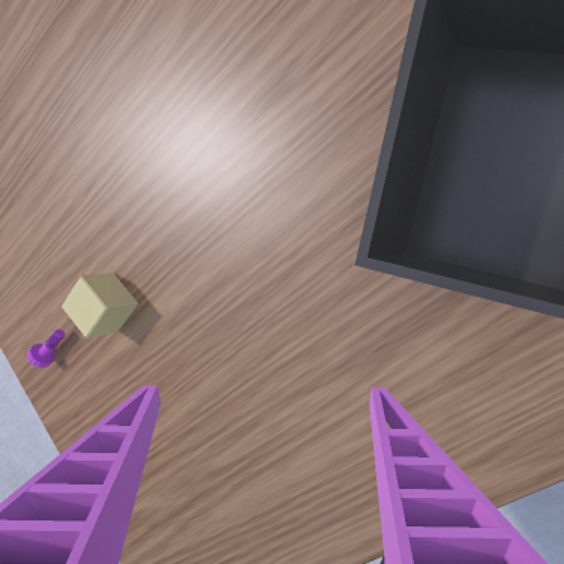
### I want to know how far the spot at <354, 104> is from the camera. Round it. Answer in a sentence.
That's 34 cm.

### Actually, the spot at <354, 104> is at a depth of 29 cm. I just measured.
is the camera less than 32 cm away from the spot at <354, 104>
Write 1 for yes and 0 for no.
1

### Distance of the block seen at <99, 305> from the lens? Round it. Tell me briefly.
Depth: 35 cm.

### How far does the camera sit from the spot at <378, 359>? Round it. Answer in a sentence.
The depth is 29 cm.

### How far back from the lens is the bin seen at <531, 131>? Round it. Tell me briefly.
25 cm.

